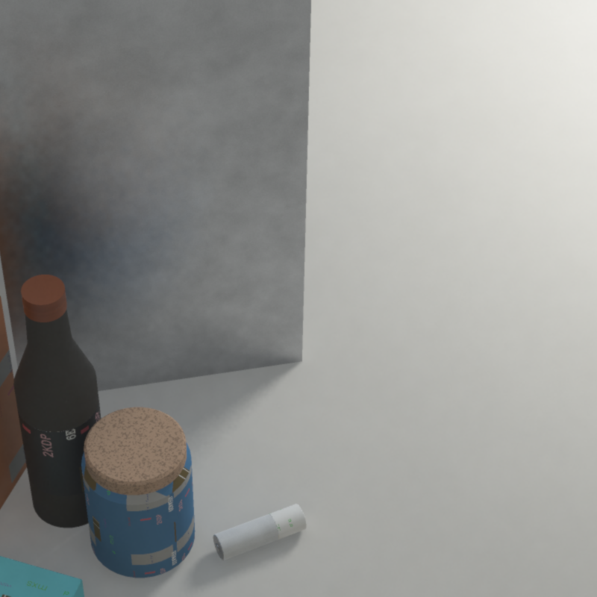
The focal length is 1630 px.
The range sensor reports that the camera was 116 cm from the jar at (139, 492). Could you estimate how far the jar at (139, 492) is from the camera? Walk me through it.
Distance from the camera = 116.0 cm, as given
So the depth is 116.0 cm.
